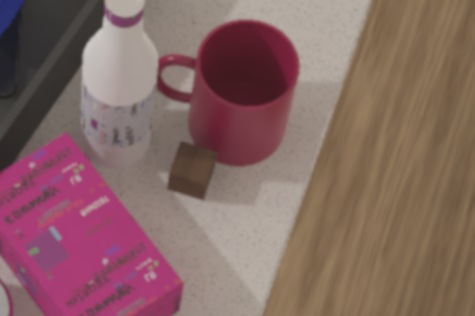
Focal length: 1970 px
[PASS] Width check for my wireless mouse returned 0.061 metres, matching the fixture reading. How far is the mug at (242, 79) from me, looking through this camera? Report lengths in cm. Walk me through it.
True size ≈ 11.2 cm
Edge pixels: (187, 122), (299, 61)
Size in the image = sqrt((299 - 187)^2 + (122 - 61)^2) = 128 px
Depth = focal length * true size / size in the image = 1970 * 11.2 / 128 = 172.4 cm
